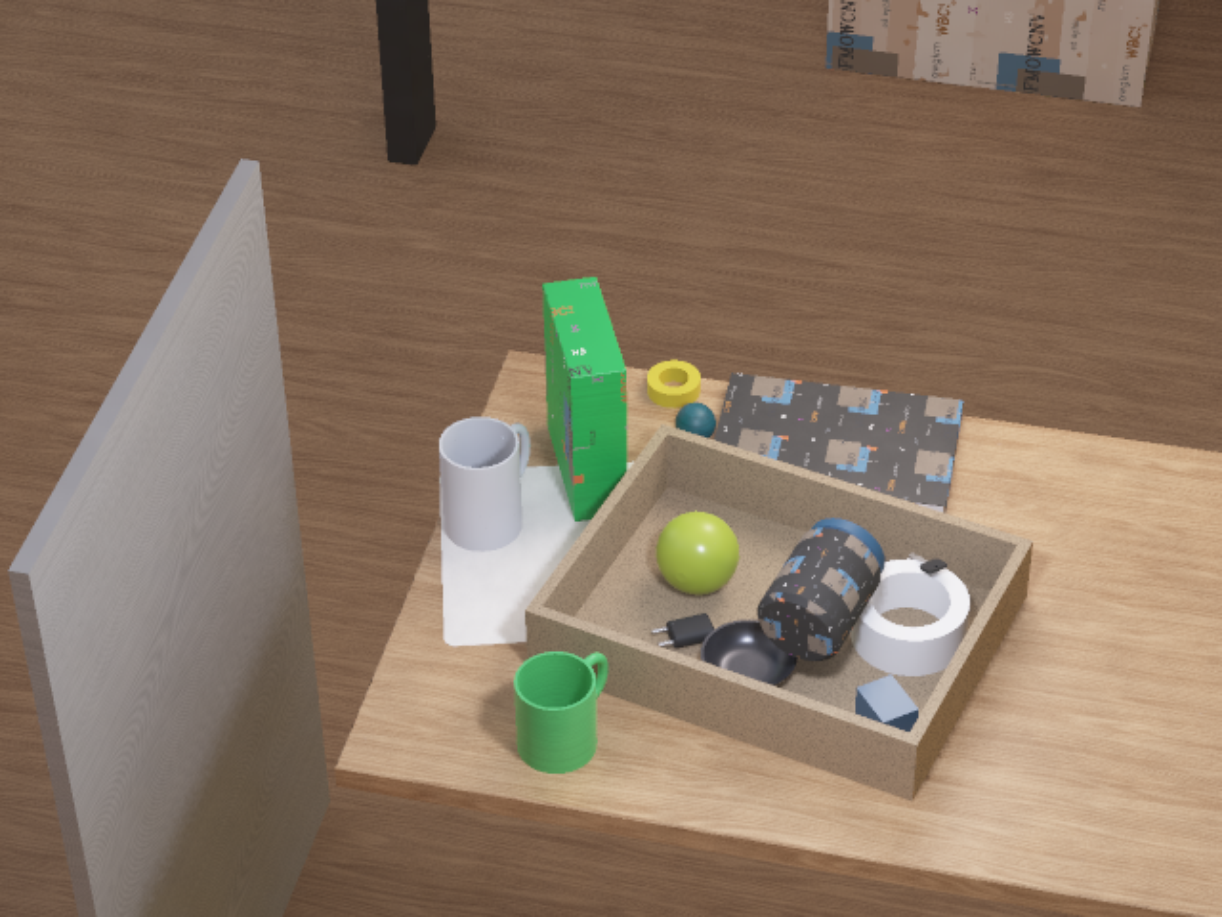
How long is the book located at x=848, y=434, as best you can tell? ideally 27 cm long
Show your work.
Depth ≈ 305.3 cm
Endpoints: (720, 417), (953, 455)
Size in pixels = √((953 - 720)² + (455 - 417)²) = 236 px
Focal length ≈ 2940 px
Real size = depth × size in pixels / focal length = 305.3 × 236 / 2940 = 24.5 cm
